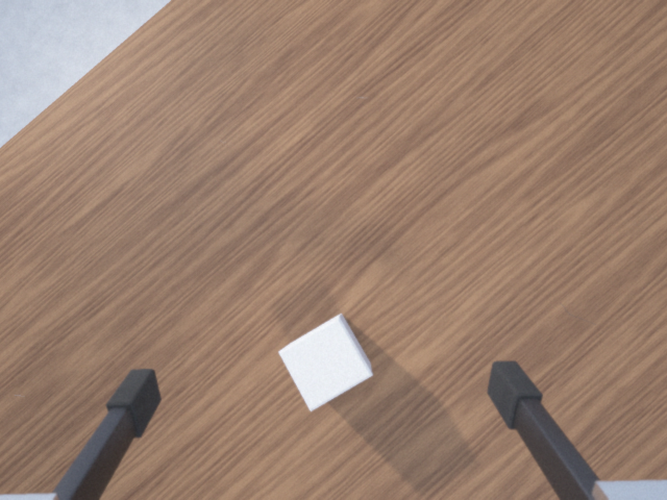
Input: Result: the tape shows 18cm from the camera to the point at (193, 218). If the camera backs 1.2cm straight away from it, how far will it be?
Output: 19.2cm
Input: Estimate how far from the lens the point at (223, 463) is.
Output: 16.4cm
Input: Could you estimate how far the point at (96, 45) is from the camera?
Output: 104.3cm
